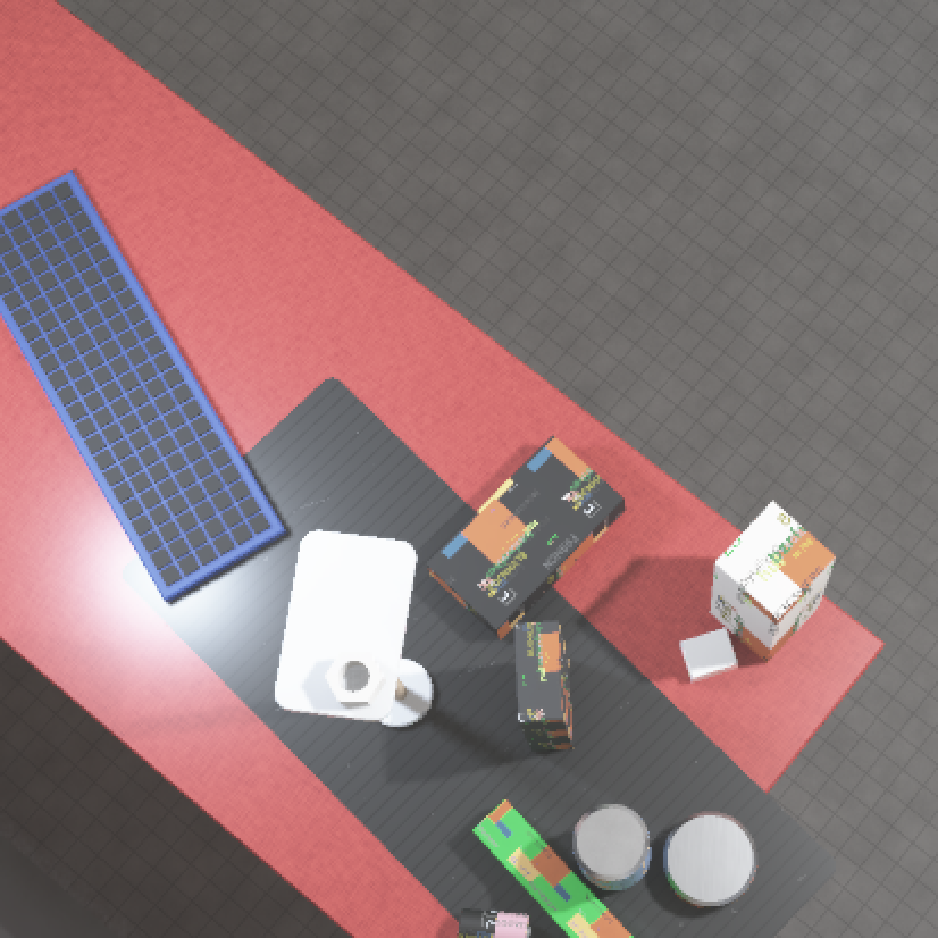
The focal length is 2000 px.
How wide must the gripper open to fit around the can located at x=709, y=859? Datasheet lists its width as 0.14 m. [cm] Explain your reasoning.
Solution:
Physical size = 14.0 cm (given)
Answer: 14.0 cm
